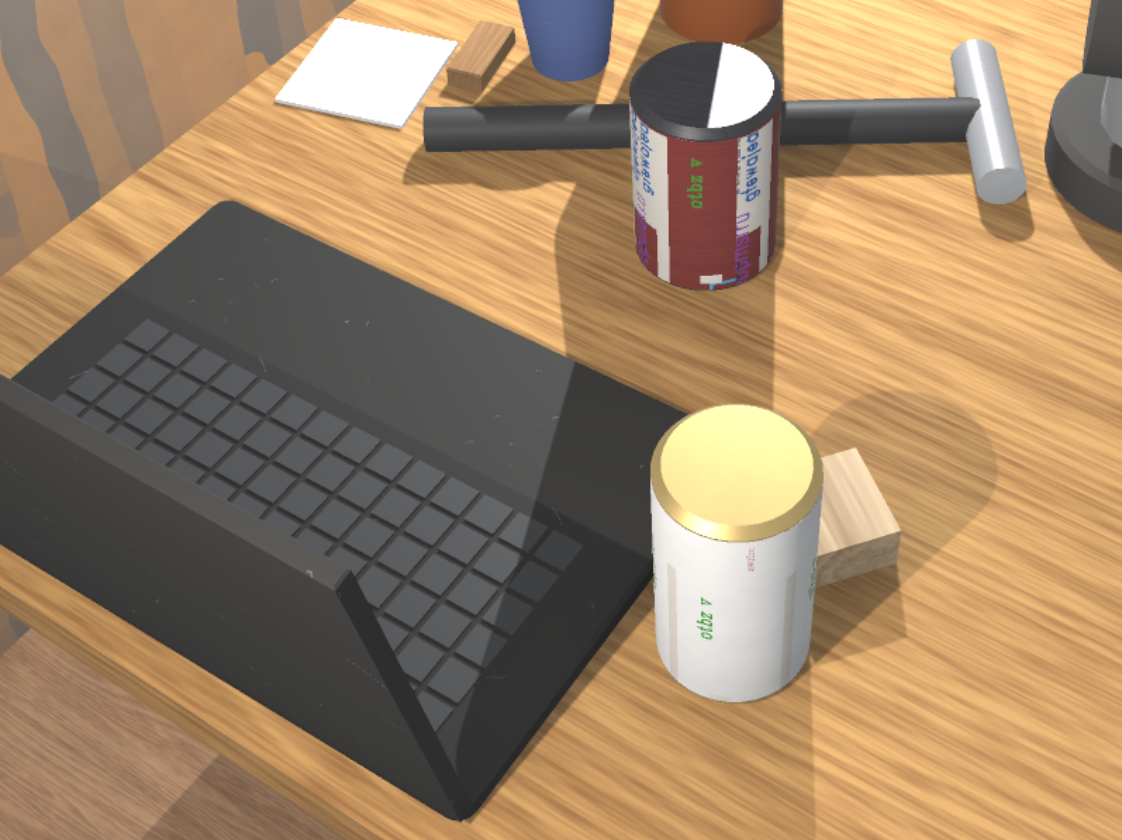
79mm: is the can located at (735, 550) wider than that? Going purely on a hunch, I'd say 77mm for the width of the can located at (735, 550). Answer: Nope
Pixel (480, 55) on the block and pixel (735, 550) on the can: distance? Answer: 454mm
